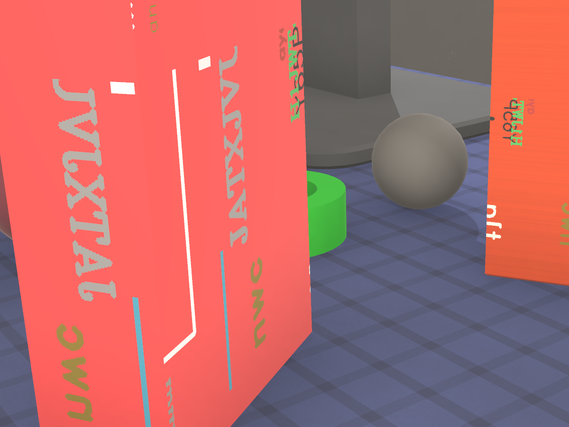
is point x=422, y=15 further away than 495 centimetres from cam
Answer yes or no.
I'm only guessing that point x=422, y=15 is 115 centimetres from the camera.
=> No
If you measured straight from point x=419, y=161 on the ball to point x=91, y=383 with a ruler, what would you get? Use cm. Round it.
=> 19
